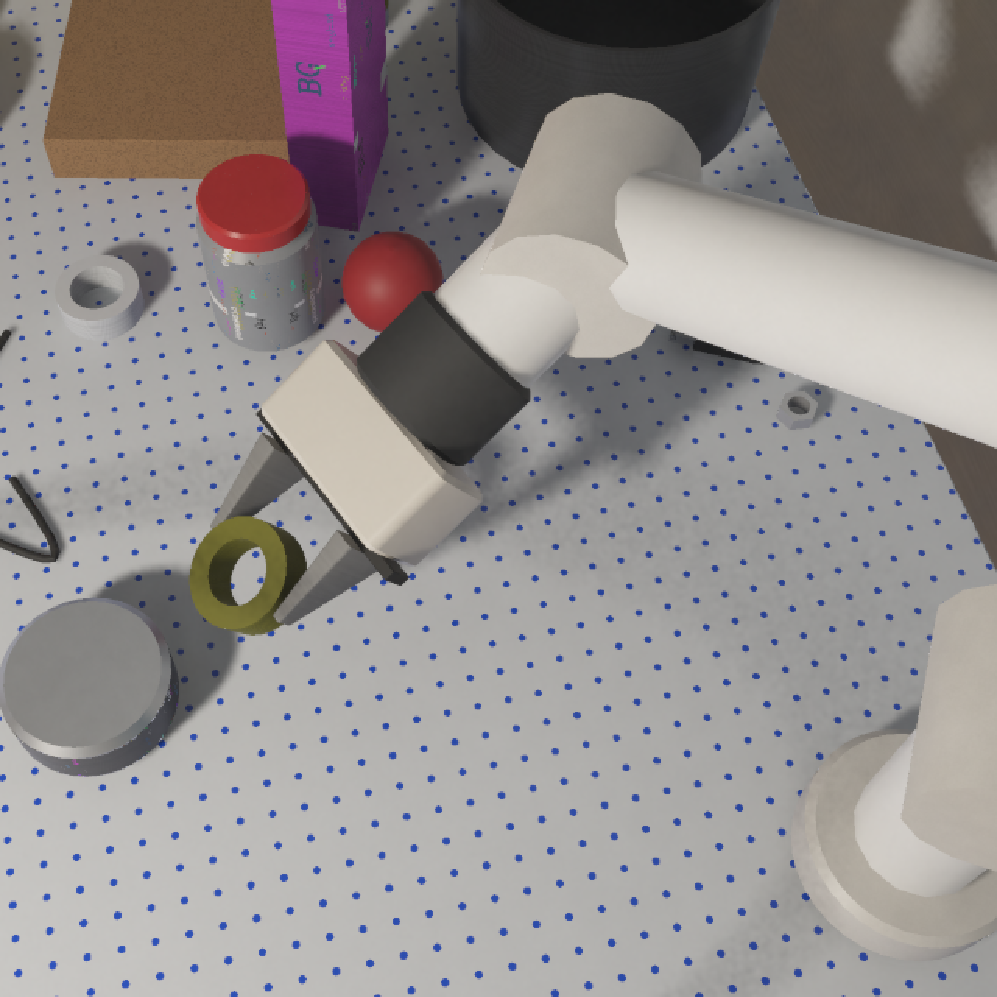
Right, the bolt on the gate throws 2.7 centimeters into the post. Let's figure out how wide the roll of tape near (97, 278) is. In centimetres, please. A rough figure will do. 5 centimeters
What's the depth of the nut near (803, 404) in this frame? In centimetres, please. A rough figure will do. 78 centimeters
